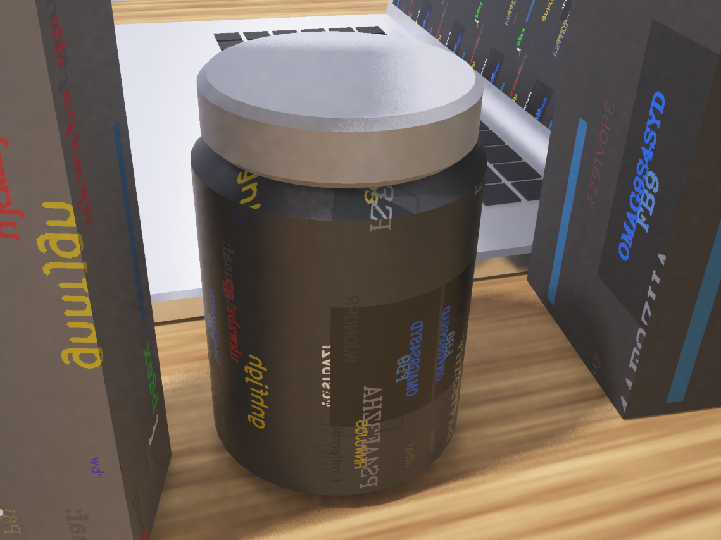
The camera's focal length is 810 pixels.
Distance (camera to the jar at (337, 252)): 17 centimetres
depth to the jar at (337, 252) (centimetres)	17
